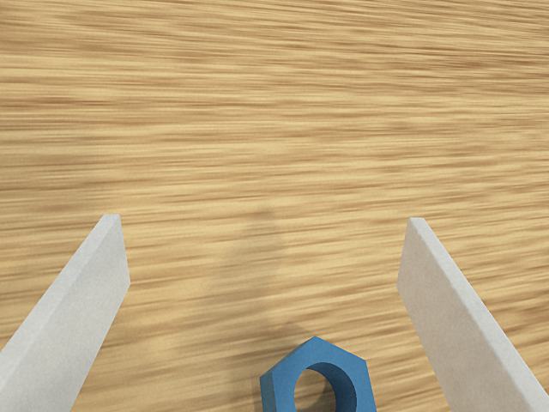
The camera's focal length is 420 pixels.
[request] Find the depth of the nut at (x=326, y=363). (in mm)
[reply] 136mm
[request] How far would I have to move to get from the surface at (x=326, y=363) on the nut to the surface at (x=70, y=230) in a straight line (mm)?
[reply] 99mm
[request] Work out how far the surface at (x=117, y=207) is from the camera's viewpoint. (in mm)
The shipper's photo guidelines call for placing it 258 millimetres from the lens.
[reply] 158mm
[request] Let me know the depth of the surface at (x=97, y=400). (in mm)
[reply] 129mm
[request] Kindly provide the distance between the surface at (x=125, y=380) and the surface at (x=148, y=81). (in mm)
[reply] 124mm
